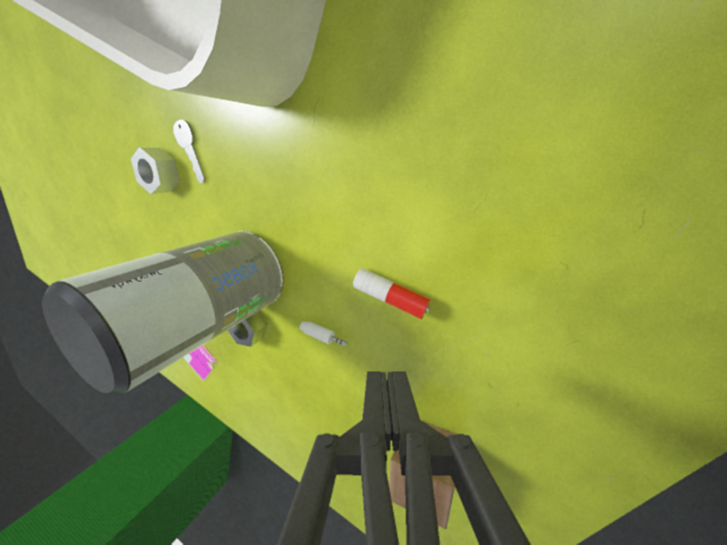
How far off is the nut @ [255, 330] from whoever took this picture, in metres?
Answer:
0.255 metres
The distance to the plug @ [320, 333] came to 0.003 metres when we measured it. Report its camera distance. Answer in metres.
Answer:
That 0.003 metres doesn't fit this picture. I'd estimate 0.23 metres.
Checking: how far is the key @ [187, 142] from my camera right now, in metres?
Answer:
0.23 metres
